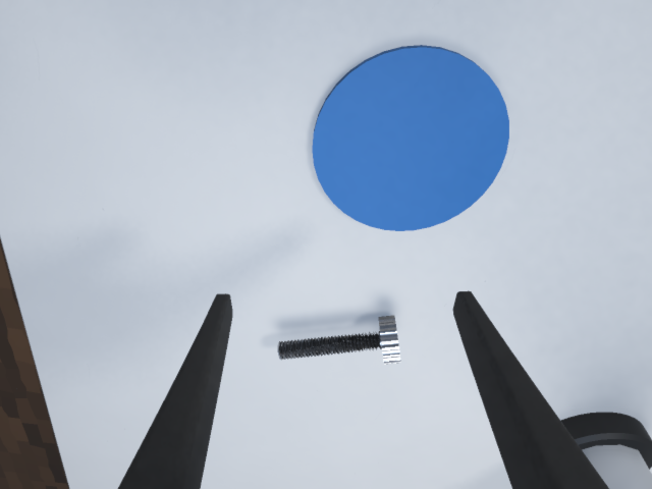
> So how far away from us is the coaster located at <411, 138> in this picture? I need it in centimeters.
Its depth is about 20.2 cm.
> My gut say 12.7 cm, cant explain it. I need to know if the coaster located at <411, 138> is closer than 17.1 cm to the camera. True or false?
false
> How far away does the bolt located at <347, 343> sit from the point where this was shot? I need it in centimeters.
About 26.7 cm.
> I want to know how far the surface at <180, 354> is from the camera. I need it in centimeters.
It's about 30.3 cm away.
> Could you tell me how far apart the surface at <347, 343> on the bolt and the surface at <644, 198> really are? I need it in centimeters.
~17.7 cm
